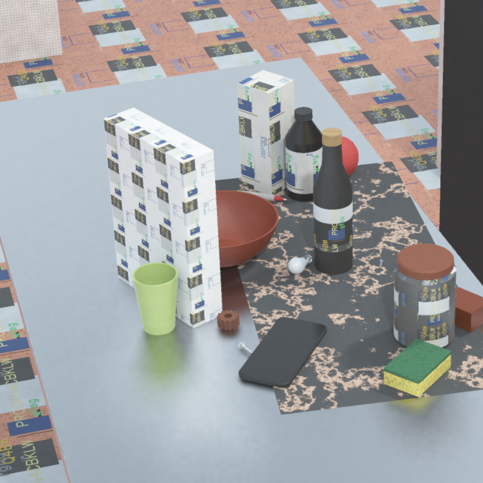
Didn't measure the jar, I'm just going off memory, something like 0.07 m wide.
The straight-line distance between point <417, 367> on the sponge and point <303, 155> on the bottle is 0.56 m.
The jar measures 0.08 m across.
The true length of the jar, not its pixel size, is 0.14 m.
